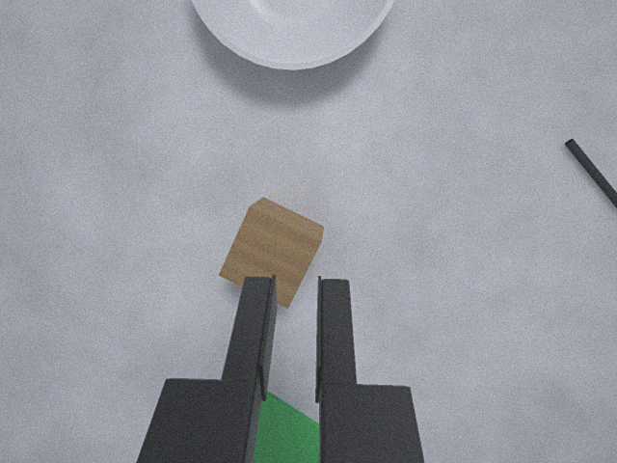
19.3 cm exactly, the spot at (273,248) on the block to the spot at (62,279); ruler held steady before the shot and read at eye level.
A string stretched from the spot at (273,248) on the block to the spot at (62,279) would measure 19.3 cm.
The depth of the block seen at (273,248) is 26.9 cm.
